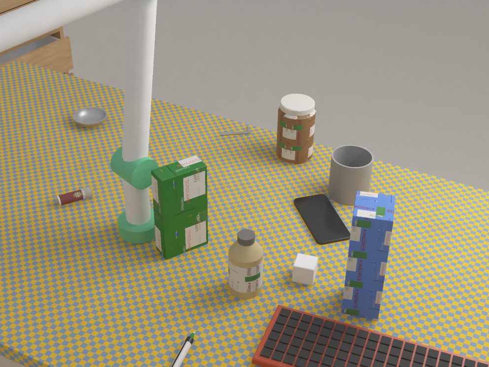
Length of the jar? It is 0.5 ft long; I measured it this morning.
No need to estimate: it's 0.5 ft.

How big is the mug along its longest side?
0.4 ft.

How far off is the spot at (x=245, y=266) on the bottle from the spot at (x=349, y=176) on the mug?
I get 1.1 ft.

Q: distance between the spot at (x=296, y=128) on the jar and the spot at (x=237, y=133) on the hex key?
I get 0.7 ft.

